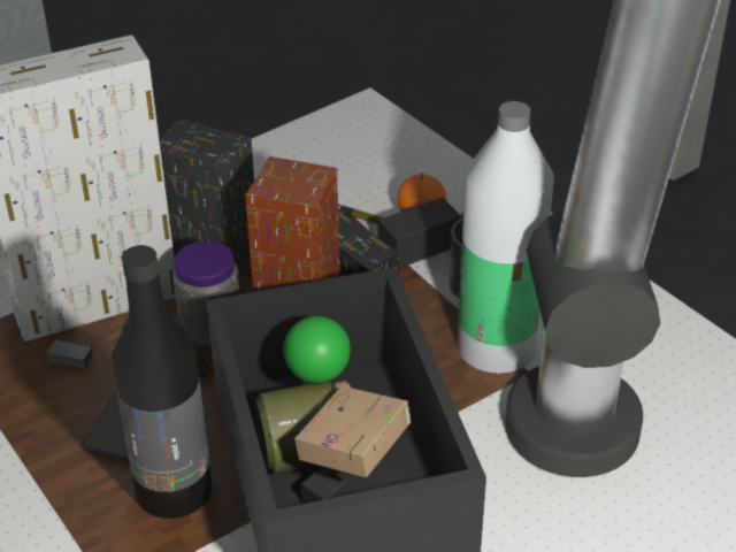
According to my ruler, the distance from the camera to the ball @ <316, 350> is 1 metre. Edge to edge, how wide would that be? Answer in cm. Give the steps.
Distance from the camera = 100.0 cm (given)
Edges: (293, 372), (339, 326)
Size in pixels = √((339 - 293)² + (372 - 326)²) = 65 px
Focal length ≈ 1360 px
Actual size = distance from the camera · size in pixels / focal length = 100.0 · 65 / 1360 = 4.8 cm
